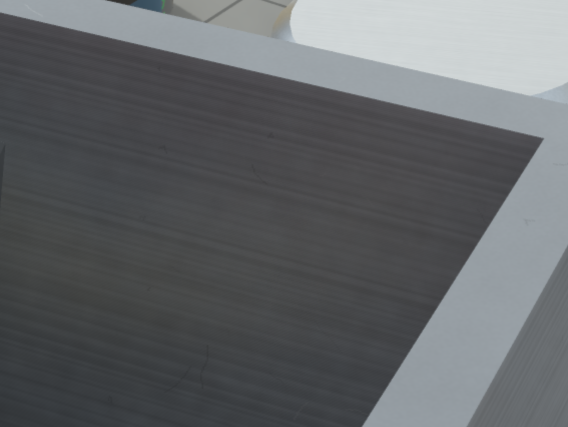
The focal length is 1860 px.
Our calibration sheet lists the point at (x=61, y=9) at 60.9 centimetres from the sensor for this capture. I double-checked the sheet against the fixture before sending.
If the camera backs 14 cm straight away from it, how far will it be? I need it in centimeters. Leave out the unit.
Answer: 74.9
